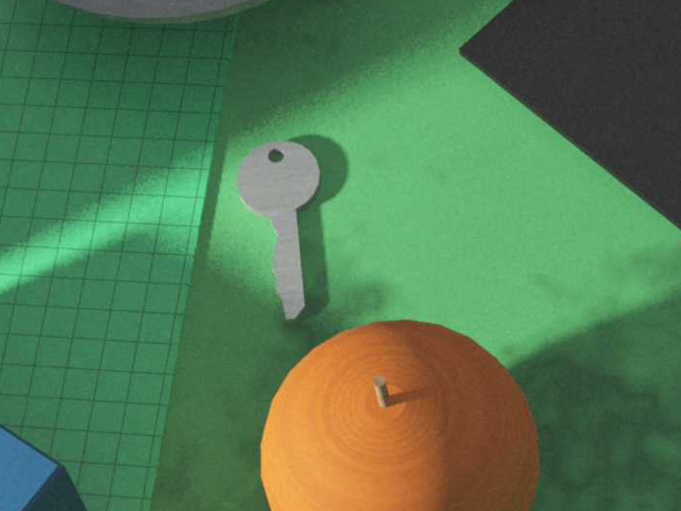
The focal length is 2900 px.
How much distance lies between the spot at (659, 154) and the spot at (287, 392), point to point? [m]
It's about 0.122 m.
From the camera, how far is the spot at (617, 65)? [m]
Depth: 0.707 m.
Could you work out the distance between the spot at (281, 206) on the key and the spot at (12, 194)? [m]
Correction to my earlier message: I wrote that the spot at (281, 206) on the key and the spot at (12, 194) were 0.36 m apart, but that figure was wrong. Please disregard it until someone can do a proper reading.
Just about 0.068 m.
